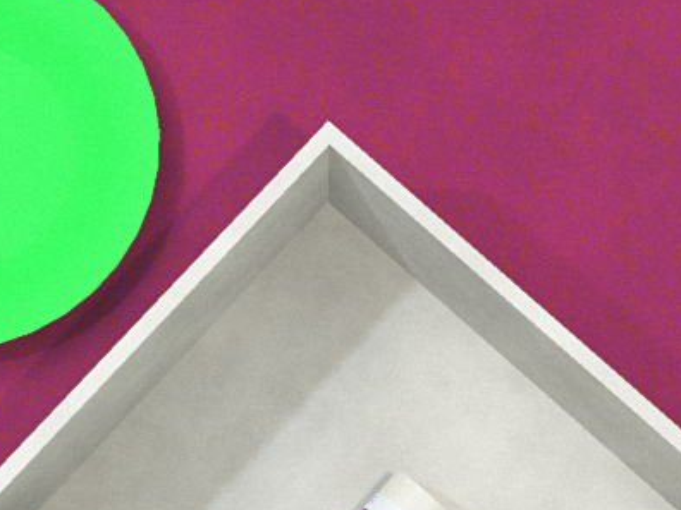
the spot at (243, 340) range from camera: 1046 millimeters
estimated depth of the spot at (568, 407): 1027 millimeters
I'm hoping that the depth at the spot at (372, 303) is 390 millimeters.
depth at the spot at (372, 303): 1052 millimeters
